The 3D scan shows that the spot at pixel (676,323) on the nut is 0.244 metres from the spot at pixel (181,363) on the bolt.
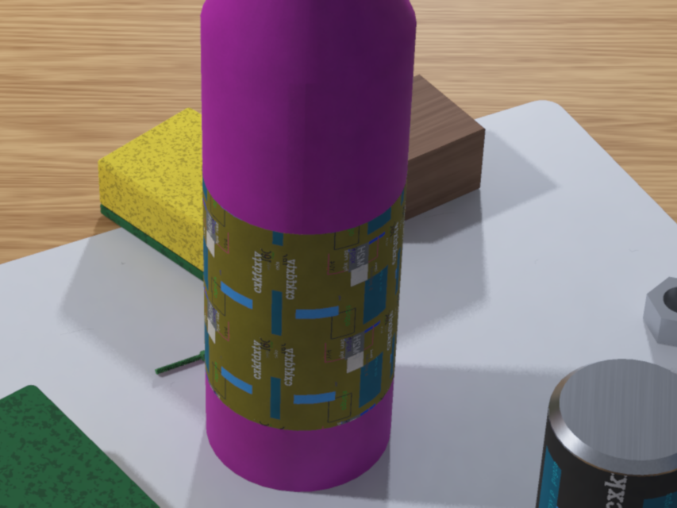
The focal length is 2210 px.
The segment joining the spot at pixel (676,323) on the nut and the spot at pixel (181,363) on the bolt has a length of 0.244 metres.
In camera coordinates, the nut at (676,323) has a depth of 1.089 metres.
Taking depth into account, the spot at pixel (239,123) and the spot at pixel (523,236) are 0.306 metres apart.
